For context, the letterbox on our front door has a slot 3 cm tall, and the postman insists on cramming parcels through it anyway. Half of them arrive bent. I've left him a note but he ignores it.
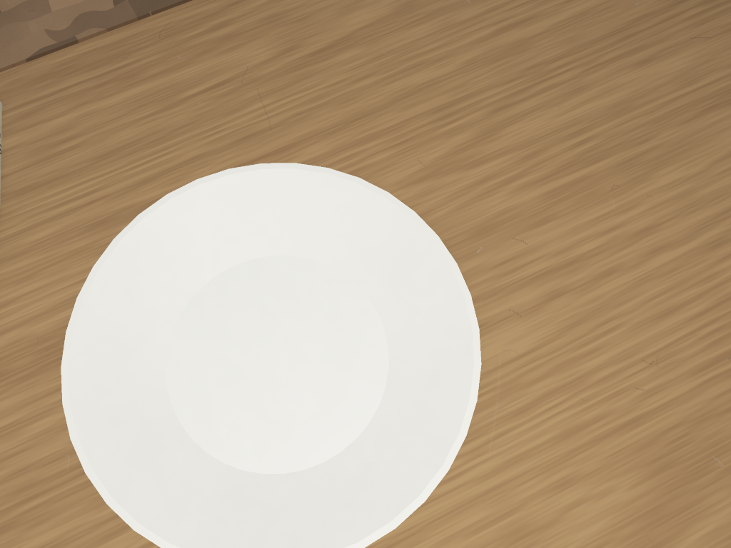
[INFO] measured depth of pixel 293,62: 38 cm
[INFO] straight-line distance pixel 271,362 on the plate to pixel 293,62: 16 cm
